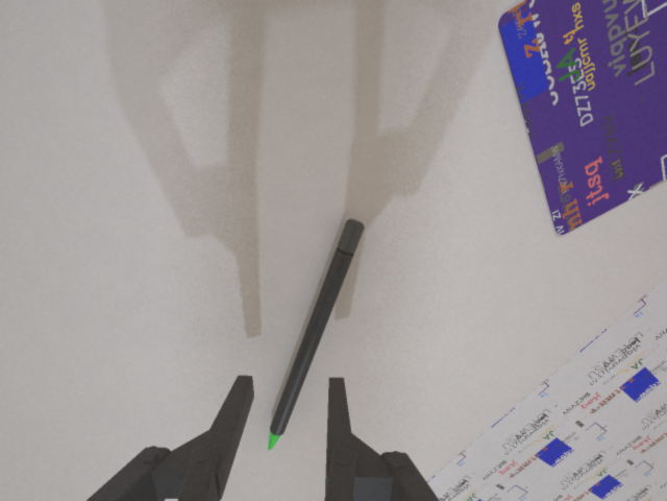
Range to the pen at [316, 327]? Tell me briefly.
Roughly 4.9 inches from the viewpoint.
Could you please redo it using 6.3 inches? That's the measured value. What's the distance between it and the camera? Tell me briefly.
Depth: 6.3 inches.
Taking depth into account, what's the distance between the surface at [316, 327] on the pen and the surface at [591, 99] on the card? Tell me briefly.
6.6 inches
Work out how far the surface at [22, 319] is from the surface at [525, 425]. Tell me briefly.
I get 11.9 inches.
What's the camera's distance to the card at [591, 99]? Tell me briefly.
Depth: 5.6 inches.
